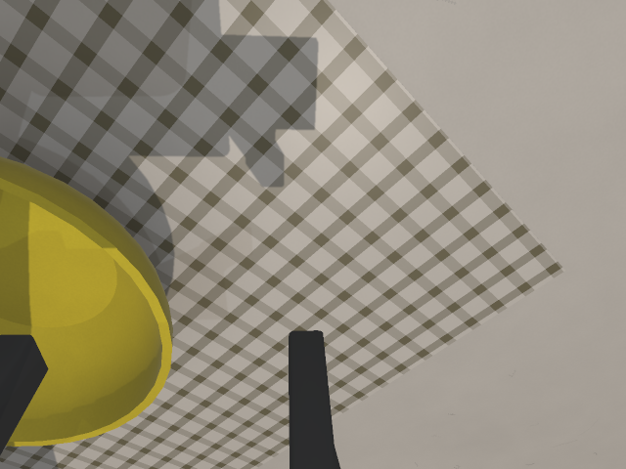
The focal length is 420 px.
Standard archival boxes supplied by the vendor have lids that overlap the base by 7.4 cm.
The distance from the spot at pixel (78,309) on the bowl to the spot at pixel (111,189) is 5.6 cm.
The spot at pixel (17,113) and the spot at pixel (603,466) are 35.9 cm apart.
